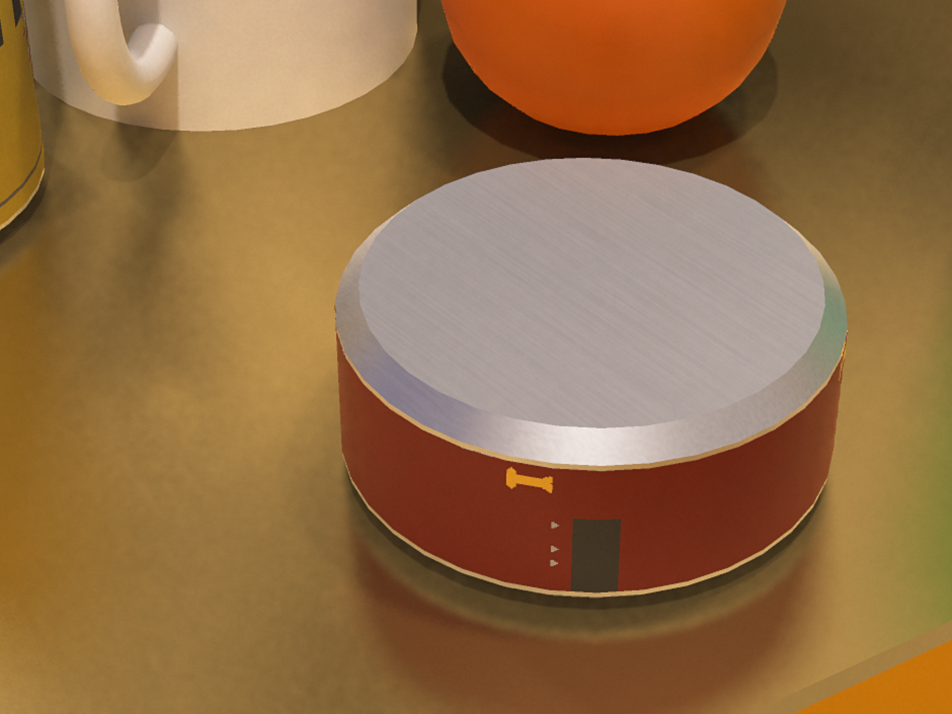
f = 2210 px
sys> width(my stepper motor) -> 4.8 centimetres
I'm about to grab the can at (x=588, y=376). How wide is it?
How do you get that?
Distance from the camera: about 35.6 cm
Edges: (338, 378), (841, 378)
Size in pixels = 841 - 338 = 503 px
True size = distance from the camera * size in pixels / focal length = 35.6 * 503 / 2210 = 8.1 cm
